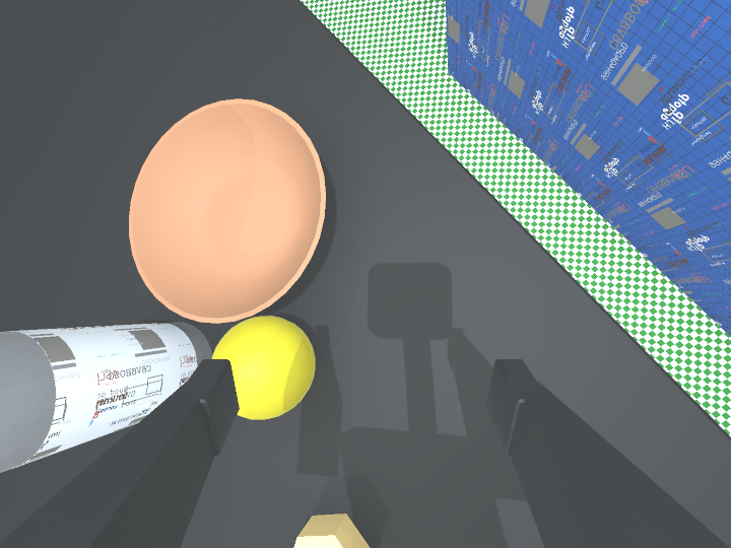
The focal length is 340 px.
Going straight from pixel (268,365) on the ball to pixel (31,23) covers 41 cm.
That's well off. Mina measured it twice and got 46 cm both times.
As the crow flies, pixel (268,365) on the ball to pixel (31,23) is 46 cm.
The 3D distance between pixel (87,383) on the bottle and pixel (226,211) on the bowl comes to 14 cm.
